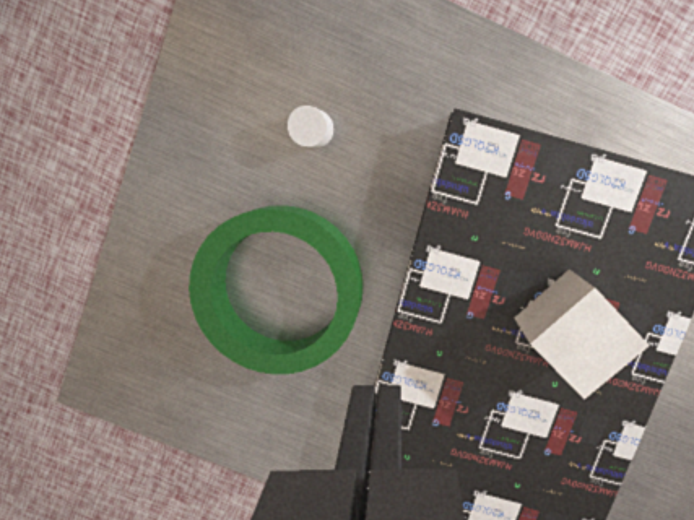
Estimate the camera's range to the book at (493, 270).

281 millimeters.

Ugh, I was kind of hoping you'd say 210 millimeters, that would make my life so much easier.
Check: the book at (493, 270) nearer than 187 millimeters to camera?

No.

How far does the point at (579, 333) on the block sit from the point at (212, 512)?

291 millimeters.

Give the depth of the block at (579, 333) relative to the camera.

239 millimeters.

